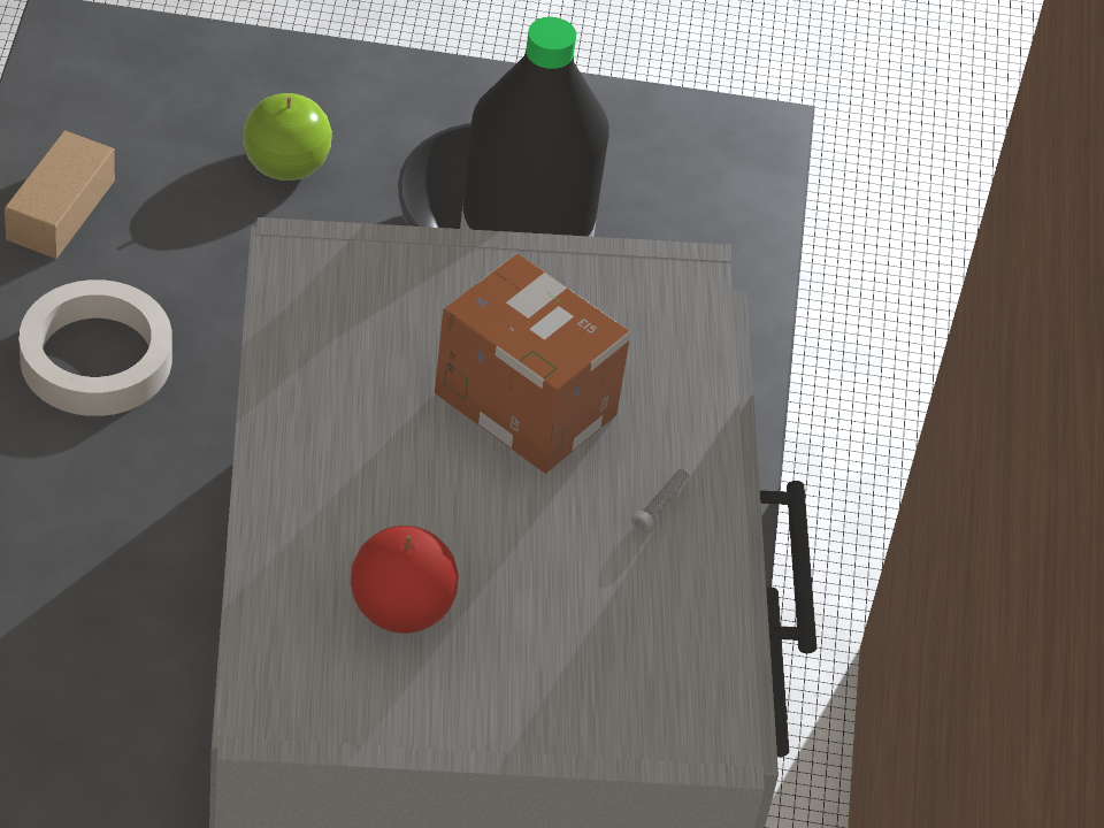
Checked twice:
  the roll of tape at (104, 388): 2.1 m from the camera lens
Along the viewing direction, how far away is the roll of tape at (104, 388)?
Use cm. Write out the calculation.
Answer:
Depth ≈ 210.0 cm (from the question)
Answer: 210.0 cm
